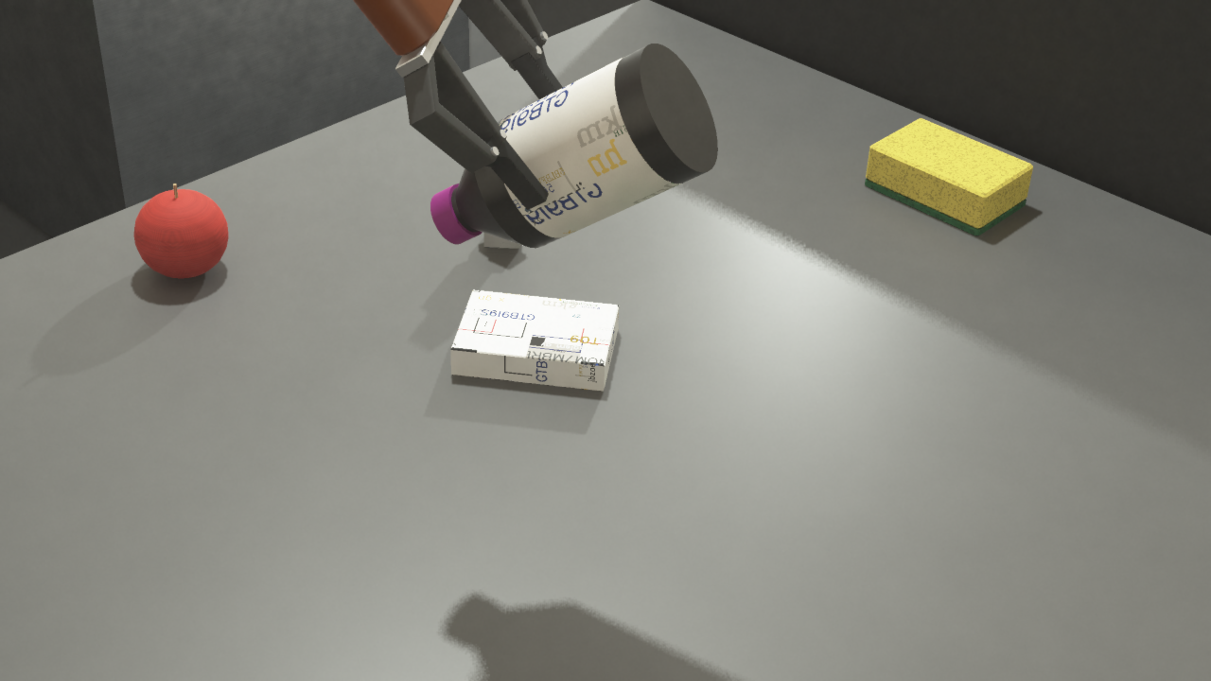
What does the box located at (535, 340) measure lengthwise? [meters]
0.104 m
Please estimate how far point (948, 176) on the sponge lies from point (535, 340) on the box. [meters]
0.371 m
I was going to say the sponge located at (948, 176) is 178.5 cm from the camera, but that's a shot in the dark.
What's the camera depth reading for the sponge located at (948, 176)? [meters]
1.256 m
